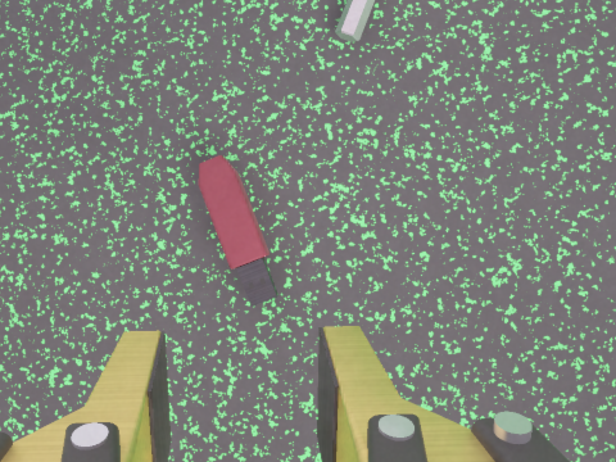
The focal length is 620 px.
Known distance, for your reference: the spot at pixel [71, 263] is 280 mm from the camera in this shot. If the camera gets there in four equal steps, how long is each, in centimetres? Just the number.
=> 7
